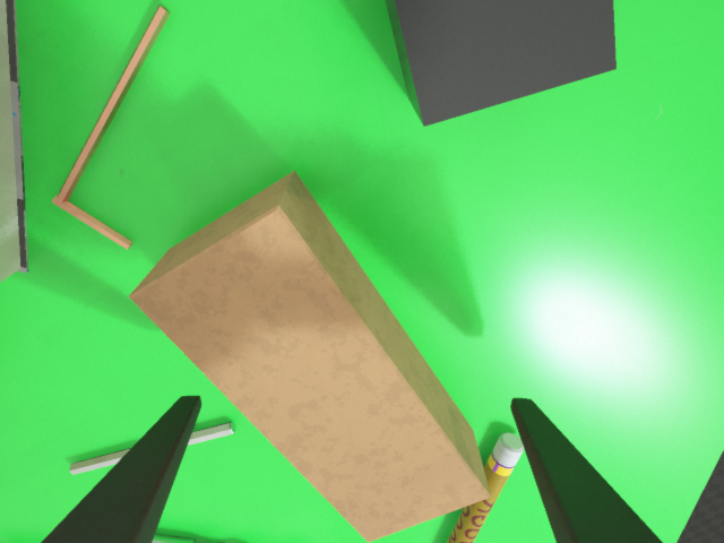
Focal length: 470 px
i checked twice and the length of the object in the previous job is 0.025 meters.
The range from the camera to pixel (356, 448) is 0.161 meters.
